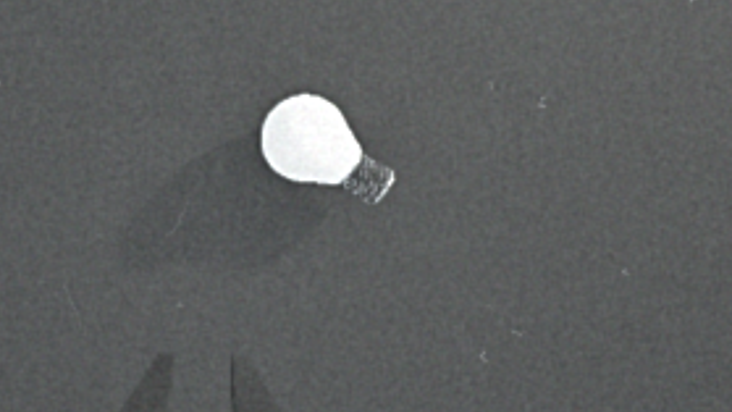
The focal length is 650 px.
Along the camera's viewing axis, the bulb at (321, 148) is 0.172m out.
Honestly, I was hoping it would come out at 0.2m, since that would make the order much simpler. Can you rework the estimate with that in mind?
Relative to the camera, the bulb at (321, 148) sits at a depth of 0.172m.
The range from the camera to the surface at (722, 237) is 0.229m.
